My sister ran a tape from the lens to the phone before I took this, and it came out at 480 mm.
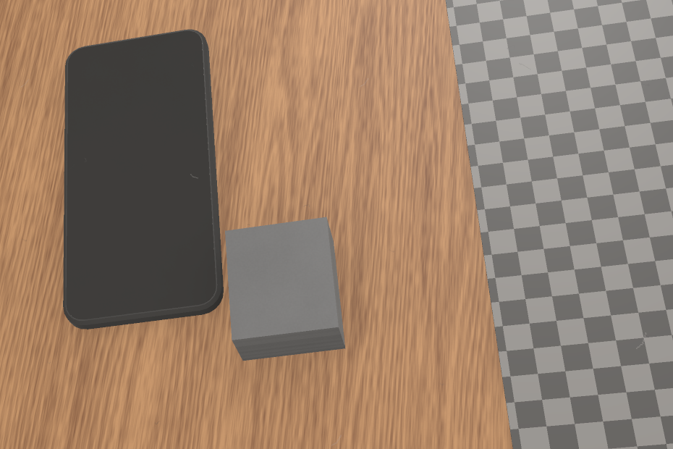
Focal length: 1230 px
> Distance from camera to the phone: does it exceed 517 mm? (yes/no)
no
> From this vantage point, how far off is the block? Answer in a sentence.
That's 430 mm.
